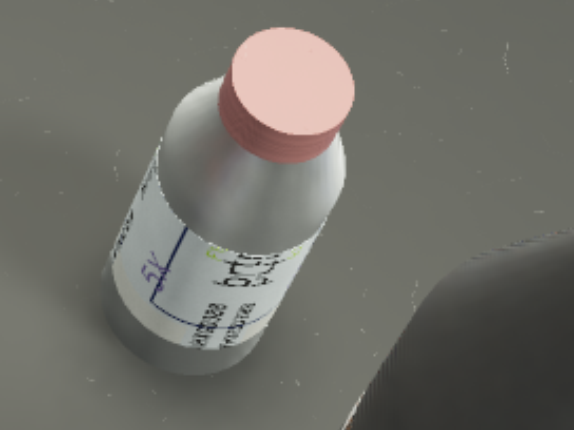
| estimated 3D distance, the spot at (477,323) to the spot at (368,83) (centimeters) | 28.7 |
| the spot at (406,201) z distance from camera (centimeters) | 84.8 |
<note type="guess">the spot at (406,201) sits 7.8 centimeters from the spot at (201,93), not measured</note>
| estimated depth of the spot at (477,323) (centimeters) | 58.3 |
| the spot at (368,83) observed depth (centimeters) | 86.4 |
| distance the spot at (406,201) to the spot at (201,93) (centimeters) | 11.9 |
